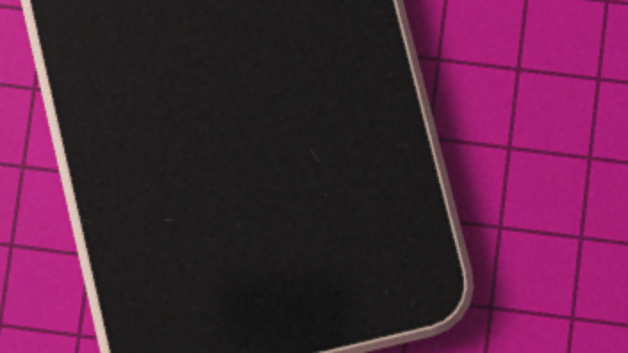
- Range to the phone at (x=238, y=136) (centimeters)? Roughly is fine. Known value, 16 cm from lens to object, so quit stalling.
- 16 cm
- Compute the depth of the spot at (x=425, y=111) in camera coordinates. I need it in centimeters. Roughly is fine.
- 16 cm
